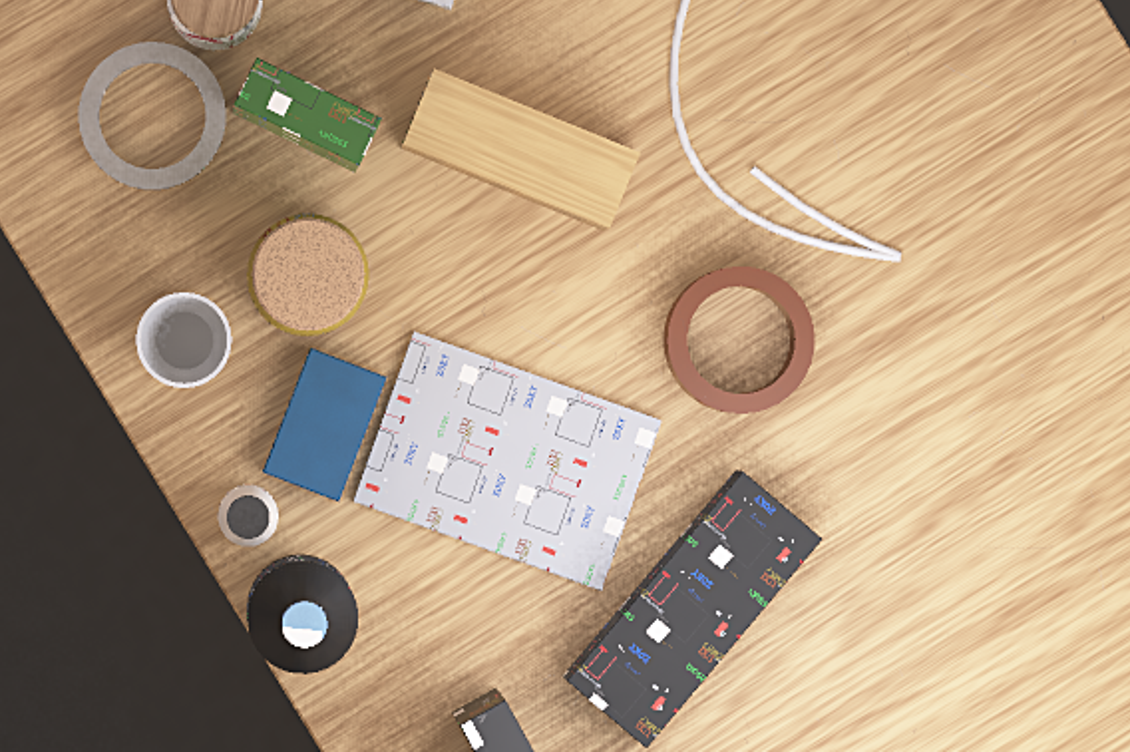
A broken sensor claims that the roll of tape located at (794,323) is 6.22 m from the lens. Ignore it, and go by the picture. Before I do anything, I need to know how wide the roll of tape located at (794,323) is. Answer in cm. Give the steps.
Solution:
Distance ≈ 463.3 cm
Edges: (686, 287), (790, 392)
Apparent span = √((790 - 686)² + (392 - 287)²) = 148 px
Focal length ≈ 6590 px
Real span = distance × apparent span / focal length = 463.3 × 148 / 6590 = 10.4 cm
